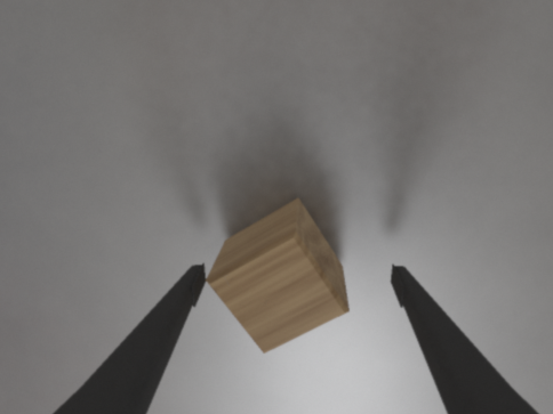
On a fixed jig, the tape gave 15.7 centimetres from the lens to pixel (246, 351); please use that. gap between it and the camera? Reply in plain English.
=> 15.7 centimetres.
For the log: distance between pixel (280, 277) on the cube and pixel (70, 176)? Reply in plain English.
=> I get 8 centimetres.
